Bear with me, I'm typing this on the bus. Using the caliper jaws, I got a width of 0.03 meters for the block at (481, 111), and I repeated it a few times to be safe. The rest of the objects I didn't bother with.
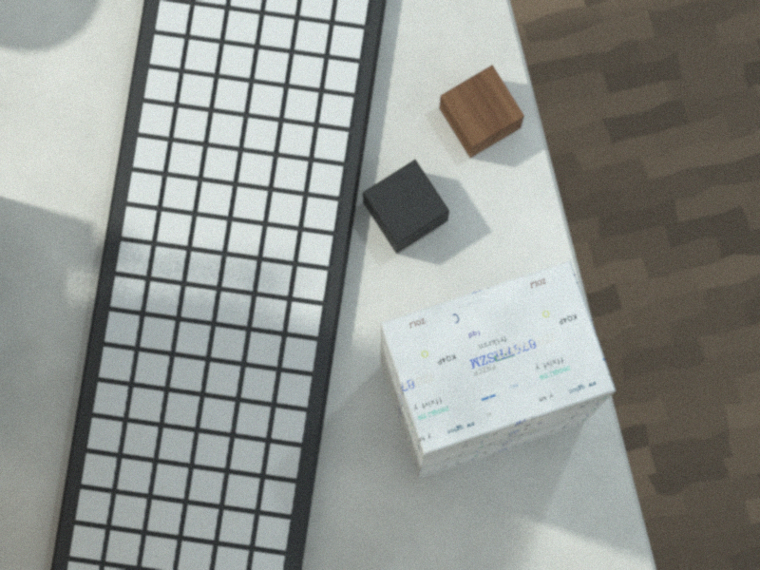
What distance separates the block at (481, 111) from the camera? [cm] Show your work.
Actual size ≈ 3.0 cm, as given
Opposite edges: (452, 128), (510, 94)
Size in the image = sqrt((510 - 452)^2 + (128 - 94)^2) = 67 px
Focal length ≈ 2410 px
Depth = focal length * actual size / size in the image = 2410 * 3.0 / 67 = 107.9 cm
